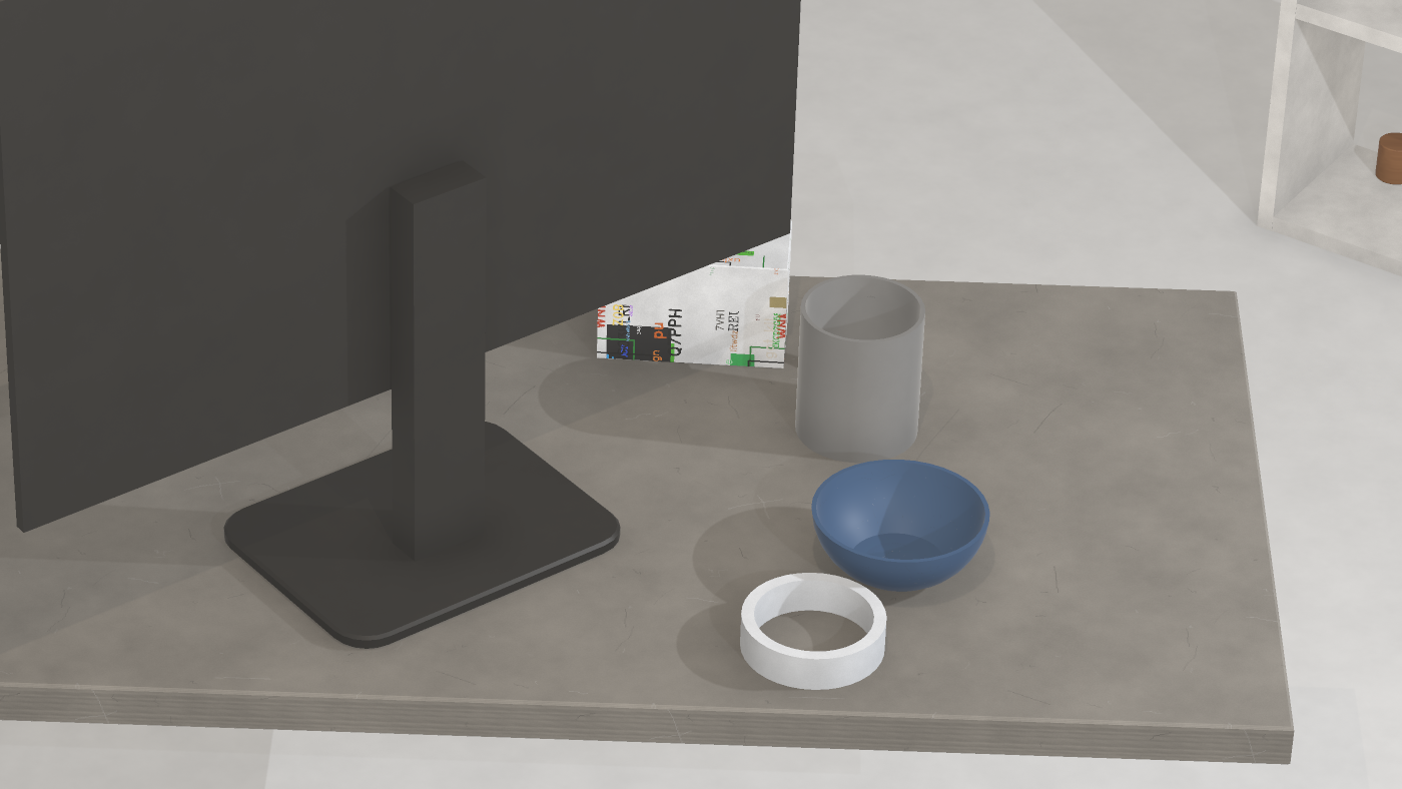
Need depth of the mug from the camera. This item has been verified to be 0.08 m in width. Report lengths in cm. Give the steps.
True size = 8.0 cm (as stated)
Edge pixels: (798, 365), (920, 371)
Size in the image = sqrt((920 - 798)**2 + (371 - 365)**2) = 122 px
Focal length ~ 4970 px
Depth = focal length * true size / size in the image = 4970 * 8.0 / 122 = 325.9 cm
